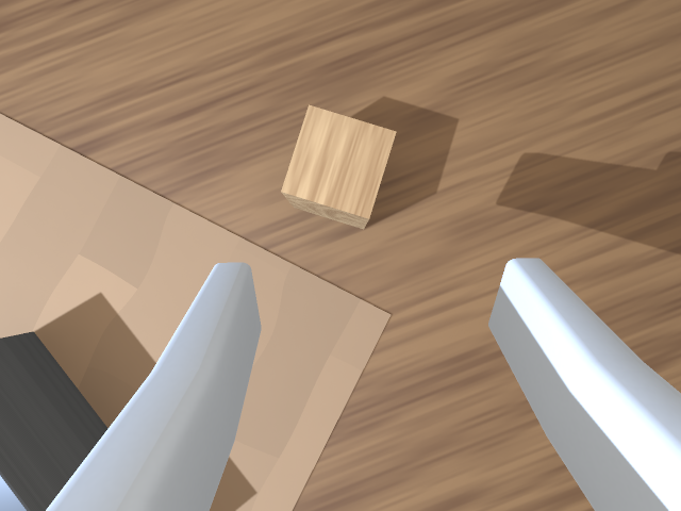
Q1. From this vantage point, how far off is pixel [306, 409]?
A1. approximately 201 mm

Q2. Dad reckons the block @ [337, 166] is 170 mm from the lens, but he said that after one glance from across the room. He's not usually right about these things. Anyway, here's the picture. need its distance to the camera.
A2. approximately 164 mm

